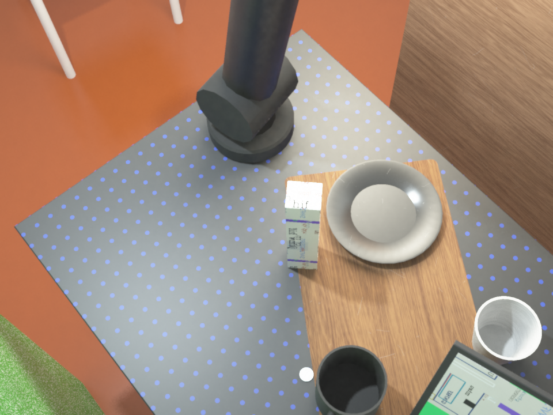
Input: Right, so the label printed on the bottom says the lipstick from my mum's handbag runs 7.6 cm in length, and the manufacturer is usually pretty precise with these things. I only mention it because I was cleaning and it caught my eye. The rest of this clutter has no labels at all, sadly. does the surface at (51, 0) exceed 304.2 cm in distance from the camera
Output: No.
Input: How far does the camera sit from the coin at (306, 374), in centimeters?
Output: 100.6 cm.
